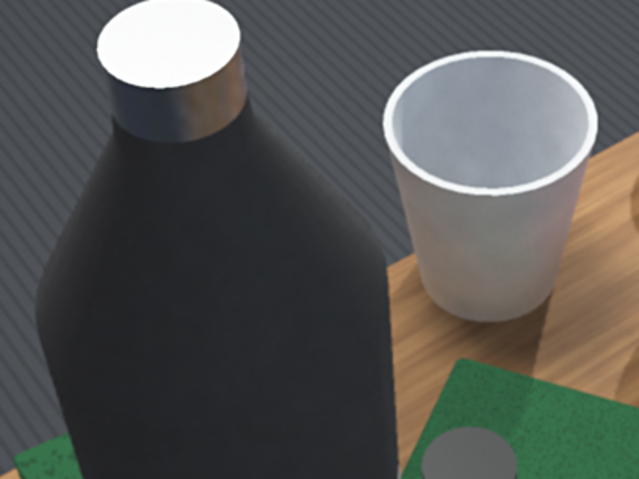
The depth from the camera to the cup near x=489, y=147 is 0.701 m.
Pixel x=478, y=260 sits 0.652 m from the camera.
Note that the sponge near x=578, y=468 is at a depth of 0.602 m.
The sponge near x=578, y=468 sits 0.602 m from the camera.
